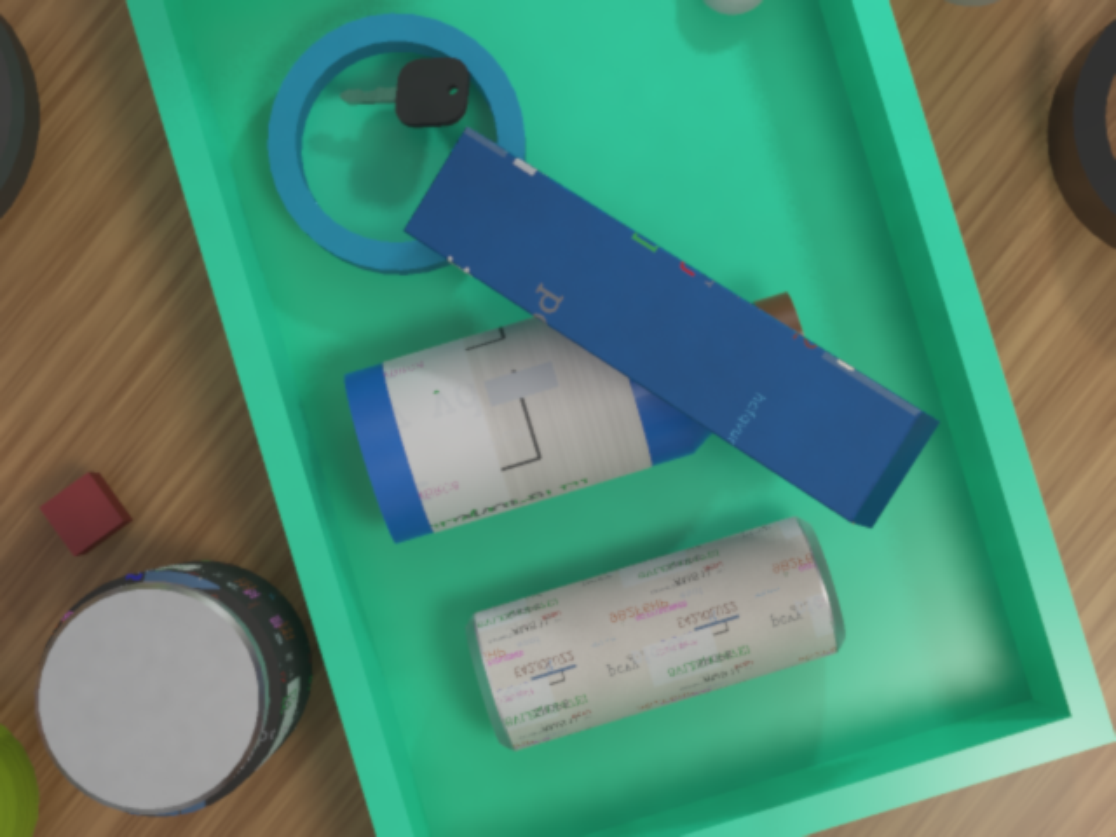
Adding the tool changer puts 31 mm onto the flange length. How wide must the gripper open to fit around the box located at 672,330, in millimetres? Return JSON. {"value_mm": 44}
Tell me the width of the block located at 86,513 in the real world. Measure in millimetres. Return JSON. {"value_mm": 25}
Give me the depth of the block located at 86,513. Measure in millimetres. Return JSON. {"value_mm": 925}
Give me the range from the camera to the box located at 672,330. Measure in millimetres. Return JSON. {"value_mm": 839}
